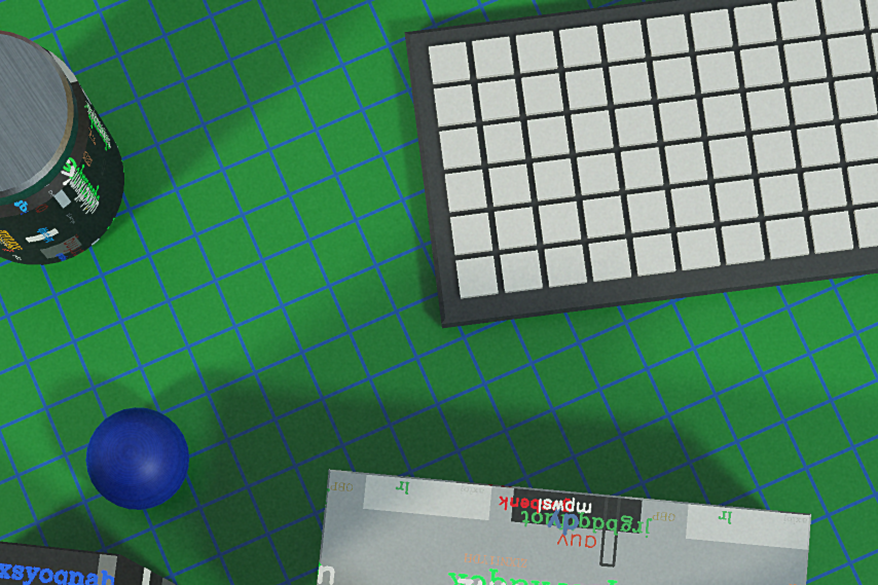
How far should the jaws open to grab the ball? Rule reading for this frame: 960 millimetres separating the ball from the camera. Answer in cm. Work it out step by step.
Depth ≈ 96.0 cm (your figure)
Endpoints: (101, 494), (173, 423)
Apparent size = √((173 - 101)² + (494 - 423)²) = 101 px
Focal length ≈ 2320 px
Physical size = depth · apparent size / focal length = 96.0 · 101 / 2320 = 4.2 cm
